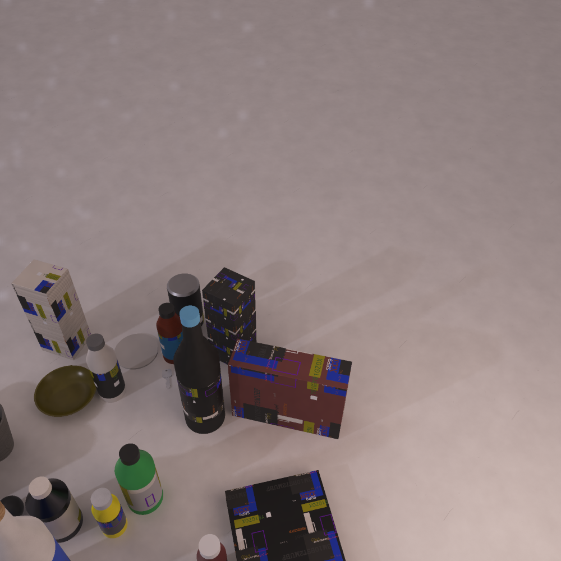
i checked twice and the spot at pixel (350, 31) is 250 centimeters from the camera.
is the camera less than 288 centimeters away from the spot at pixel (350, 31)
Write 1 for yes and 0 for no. 1
